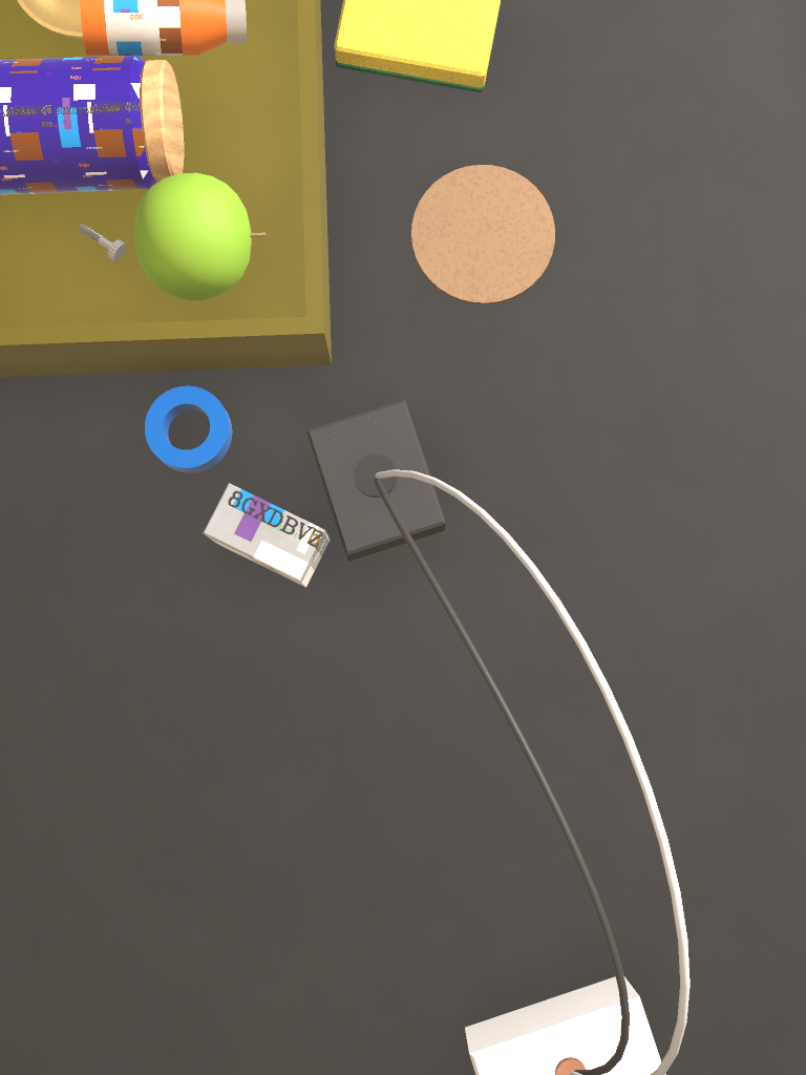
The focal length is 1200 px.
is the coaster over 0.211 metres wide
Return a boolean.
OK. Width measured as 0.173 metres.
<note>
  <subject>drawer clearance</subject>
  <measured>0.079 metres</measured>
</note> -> False
